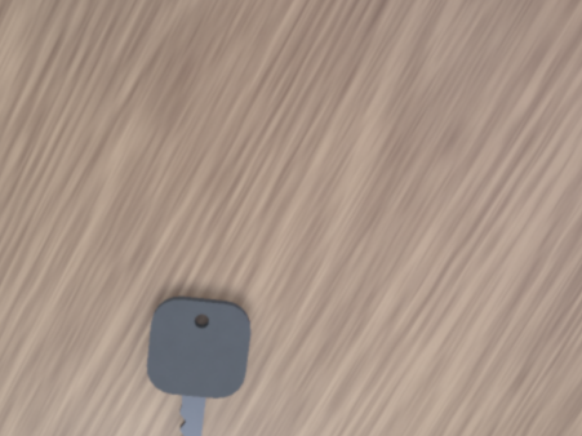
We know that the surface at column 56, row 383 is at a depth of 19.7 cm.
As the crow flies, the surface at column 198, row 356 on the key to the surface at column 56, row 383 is 4 cm.
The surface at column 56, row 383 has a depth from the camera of 19.7 cm.
